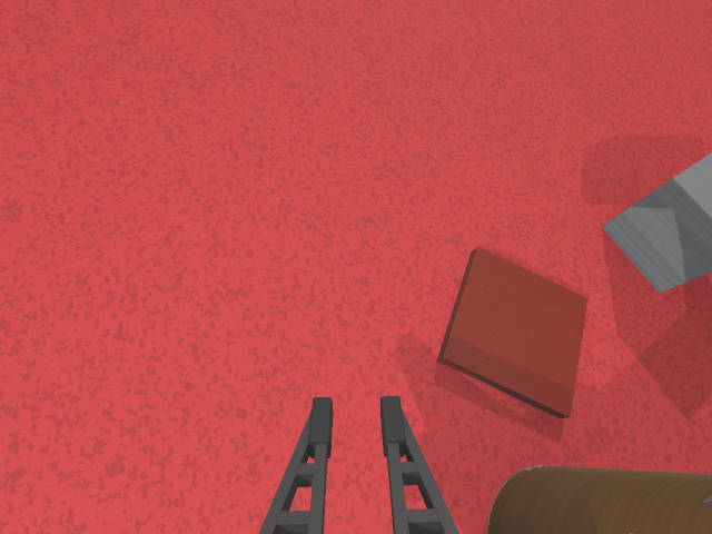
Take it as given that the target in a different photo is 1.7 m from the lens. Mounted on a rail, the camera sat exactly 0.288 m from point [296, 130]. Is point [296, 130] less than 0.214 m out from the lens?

nope

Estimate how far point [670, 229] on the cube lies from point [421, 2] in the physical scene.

approx. 0.284 m

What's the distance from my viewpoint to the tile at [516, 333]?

approx. 0.246 m

